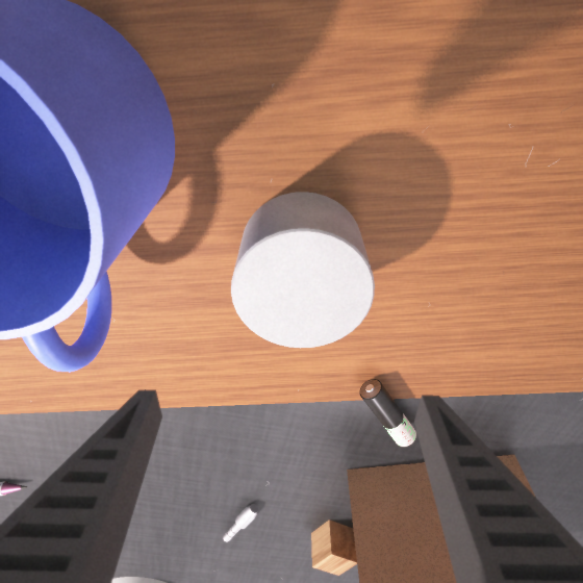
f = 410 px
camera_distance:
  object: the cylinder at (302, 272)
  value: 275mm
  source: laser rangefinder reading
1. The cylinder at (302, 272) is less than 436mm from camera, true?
Yes
